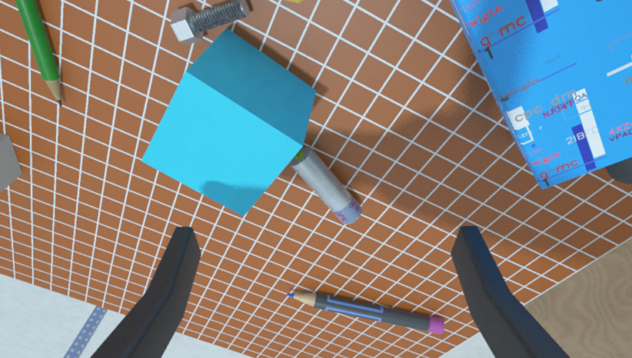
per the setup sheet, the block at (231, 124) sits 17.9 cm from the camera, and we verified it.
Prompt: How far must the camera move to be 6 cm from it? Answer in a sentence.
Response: That would be 11.9 cm.

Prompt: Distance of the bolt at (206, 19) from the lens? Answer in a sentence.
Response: Along the camera's viewing axis, the bolt at (206, 19) is 19.9 cm out.

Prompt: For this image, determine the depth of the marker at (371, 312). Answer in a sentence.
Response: The marker at (371, 312) has a depth from the camera of 35.1 cm.

